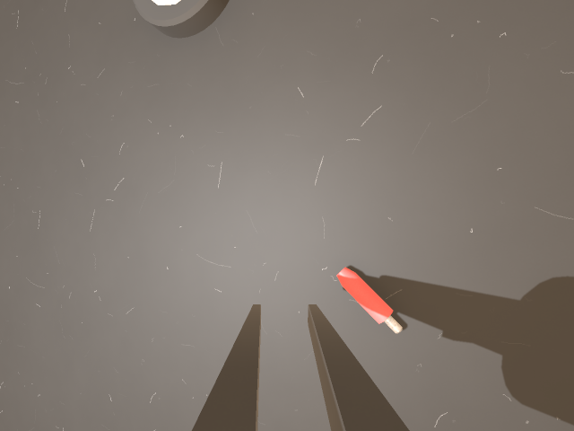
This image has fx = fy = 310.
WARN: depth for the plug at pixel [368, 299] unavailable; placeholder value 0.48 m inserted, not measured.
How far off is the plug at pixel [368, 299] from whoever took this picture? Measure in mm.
192 millimetres

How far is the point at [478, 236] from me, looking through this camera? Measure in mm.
185 millimetres

